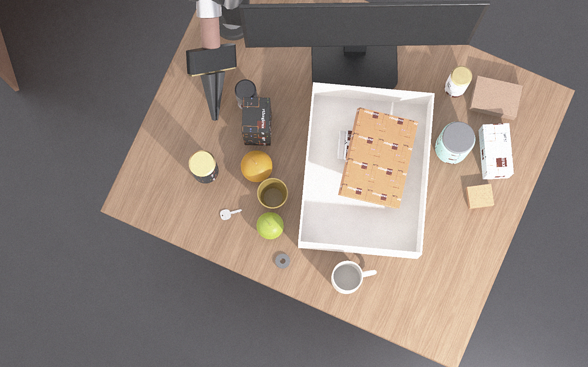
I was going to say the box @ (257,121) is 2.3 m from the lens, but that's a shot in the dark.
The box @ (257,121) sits 2.9 m from the camera.
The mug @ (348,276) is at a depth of 3 m.
